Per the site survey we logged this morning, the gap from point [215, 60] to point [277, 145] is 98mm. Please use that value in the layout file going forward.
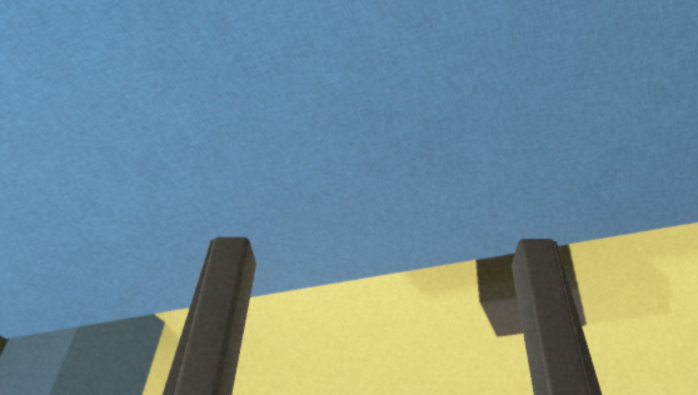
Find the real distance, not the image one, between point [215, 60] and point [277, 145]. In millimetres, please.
98mm

